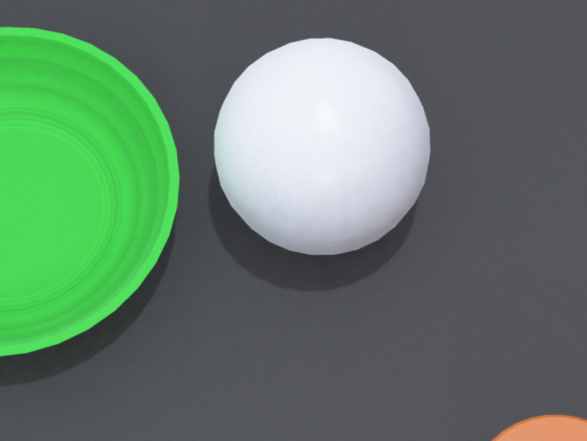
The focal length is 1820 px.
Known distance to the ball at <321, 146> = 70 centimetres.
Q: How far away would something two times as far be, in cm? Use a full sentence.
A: That comes to 140 cm.
